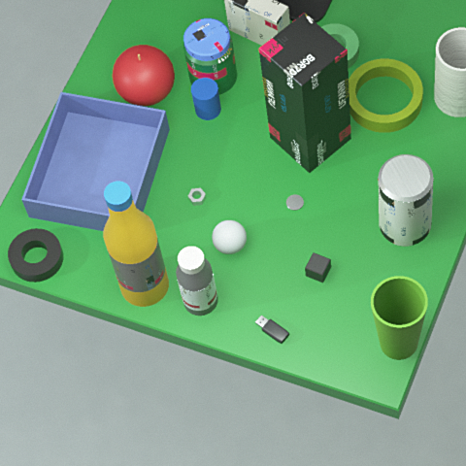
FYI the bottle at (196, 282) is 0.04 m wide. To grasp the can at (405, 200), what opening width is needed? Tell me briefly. 0.06 m wide.
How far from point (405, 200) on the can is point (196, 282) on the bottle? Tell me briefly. Straight line: 0.26 m.
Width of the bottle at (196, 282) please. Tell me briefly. 0.04 m wide.
